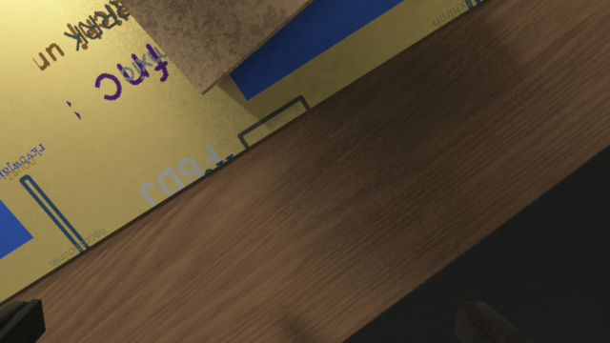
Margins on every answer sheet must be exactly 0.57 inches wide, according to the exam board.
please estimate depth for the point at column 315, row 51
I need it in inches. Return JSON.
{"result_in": 7}

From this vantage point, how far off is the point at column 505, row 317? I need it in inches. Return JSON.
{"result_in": 40}

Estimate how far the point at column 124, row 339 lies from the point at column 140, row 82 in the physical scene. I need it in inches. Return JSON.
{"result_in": 4}

